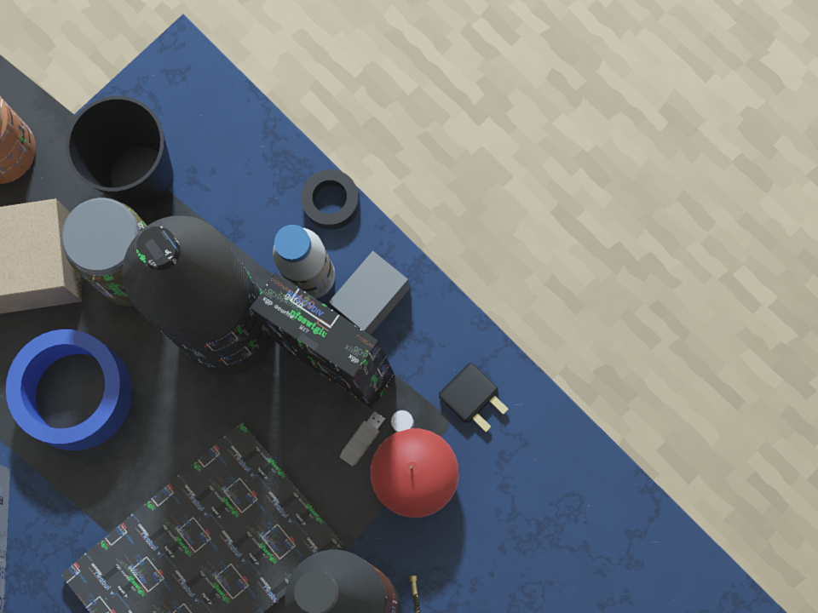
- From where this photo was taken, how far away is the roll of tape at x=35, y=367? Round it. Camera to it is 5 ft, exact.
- 5 ft.
